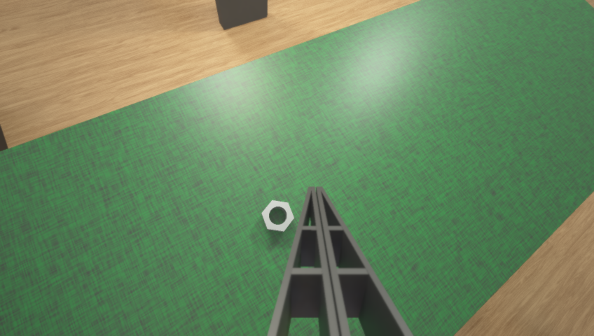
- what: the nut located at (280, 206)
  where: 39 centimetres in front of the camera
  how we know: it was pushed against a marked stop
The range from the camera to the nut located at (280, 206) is 39 centimetres.
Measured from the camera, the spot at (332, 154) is 46.4 centimetres away.
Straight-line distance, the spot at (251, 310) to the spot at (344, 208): 23.4 centimetres.
